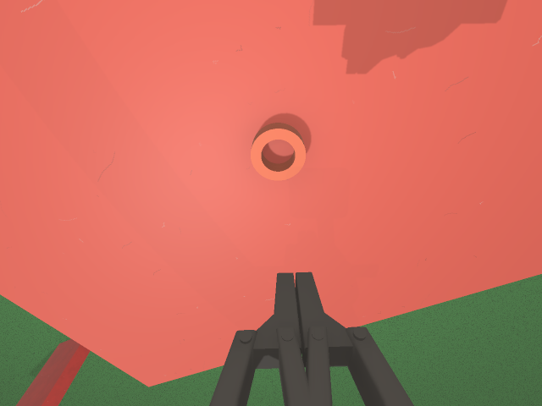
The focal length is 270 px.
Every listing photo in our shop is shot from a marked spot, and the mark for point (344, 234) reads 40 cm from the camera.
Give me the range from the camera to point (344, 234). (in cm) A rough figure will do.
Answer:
40
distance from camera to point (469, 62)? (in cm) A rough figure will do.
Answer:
28
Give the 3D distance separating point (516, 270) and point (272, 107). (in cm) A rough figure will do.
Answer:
47
